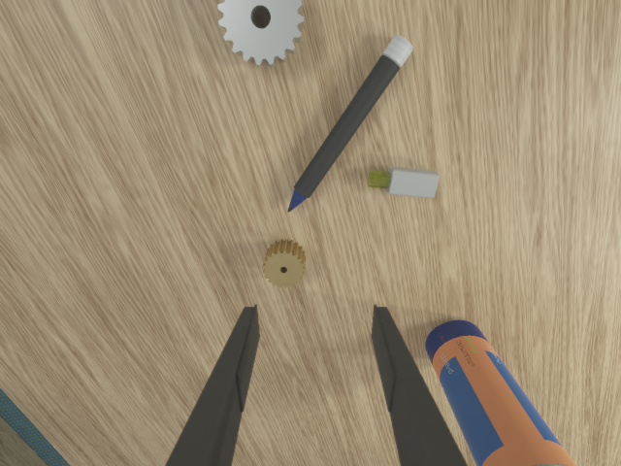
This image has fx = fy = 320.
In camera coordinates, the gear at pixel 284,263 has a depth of 0.252 m.
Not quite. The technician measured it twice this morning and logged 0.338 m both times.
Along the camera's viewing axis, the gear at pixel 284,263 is 0.338 m out.
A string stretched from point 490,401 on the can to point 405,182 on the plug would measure 0.217 m.
